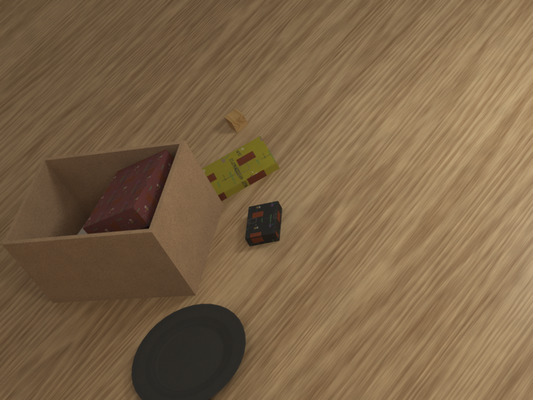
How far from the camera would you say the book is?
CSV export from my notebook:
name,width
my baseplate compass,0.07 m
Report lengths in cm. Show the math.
Physical size ≈ 15.9 cm
Endpoints: (212, 184), (270, 152)
Size in pixels = √((270 − 212)² + (184 − 152)²) = 66 px
Focal length ≈ 980 px
Distance from the camera = focal length × physical size ÷ size in pixels = 980 × 15.9 ÷ 66 = 236.1 cm
